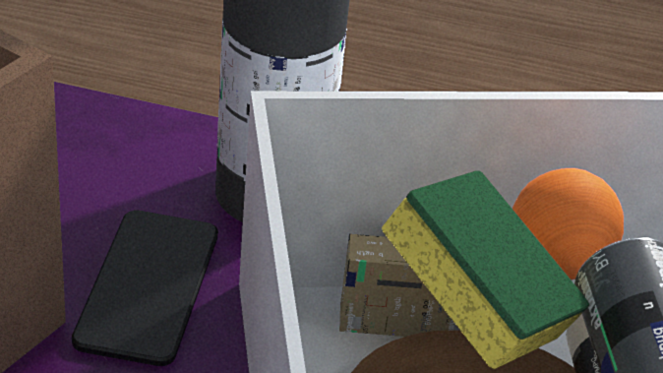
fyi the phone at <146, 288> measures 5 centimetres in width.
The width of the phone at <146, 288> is 5 centimetres.
